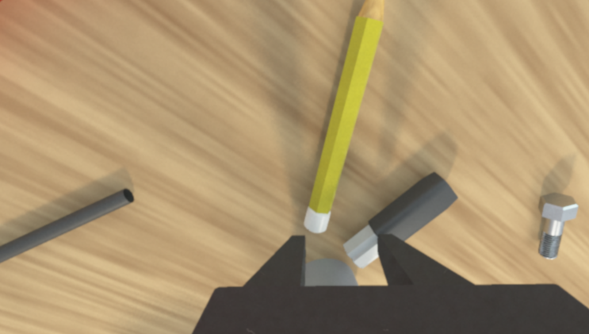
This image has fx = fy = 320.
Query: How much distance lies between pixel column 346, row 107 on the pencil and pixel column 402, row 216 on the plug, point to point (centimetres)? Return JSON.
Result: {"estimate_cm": 5.1}
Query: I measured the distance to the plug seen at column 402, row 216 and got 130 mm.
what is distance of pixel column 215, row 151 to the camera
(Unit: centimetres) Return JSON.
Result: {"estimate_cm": 12}
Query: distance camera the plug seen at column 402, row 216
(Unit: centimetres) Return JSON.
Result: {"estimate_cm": 13}
